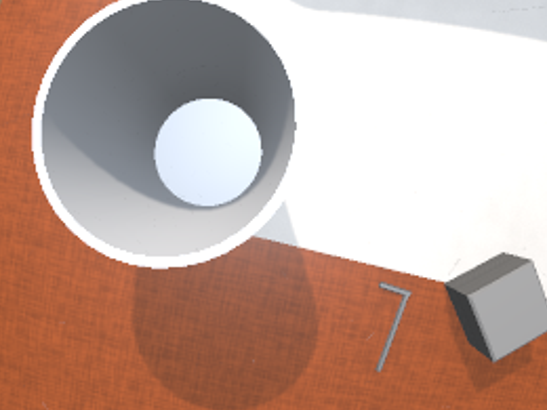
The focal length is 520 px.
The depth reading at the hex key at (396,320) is 9.6 inches.
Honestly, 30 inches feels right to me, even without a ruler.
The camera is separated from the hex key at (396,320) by 9.6 inches.
